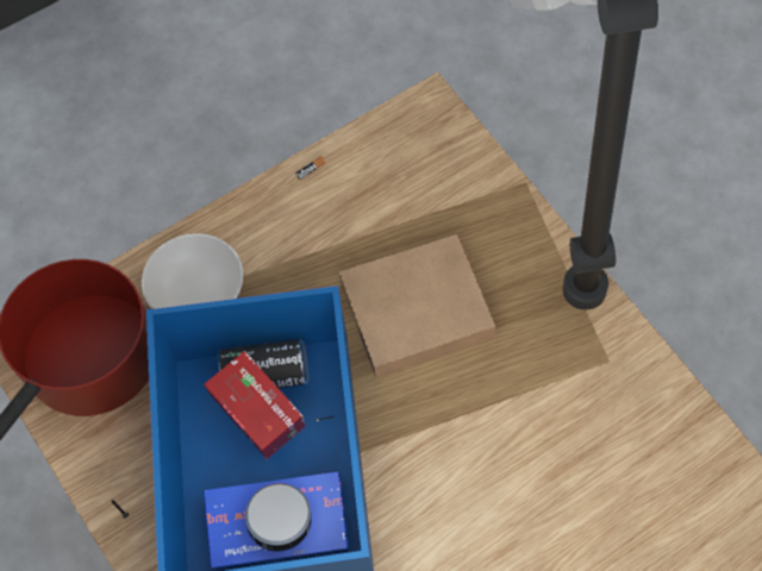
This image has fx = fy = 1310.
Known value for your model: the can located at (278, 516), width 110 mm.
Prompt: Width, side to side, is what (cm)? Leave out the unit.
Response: 11

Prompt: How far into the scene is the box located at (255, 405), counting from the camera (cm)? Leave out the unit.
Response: 228

